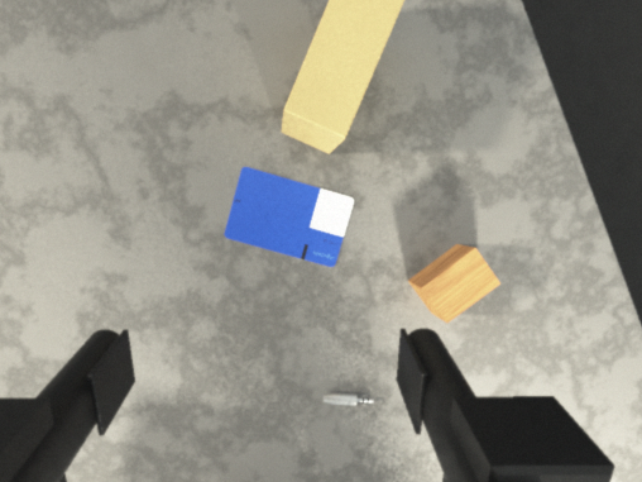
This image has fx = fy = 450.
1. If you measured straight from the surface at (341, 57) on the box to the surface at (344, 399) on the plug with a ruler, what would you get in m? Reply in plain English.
roughly 0.238 m
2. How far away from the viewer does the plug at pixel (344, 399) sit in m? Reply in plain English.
Somewhere near 0.339 m.
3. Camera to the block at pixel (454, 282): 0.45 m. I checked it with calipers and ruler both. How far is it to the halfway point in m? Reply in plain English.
That comes to 0.225 m.
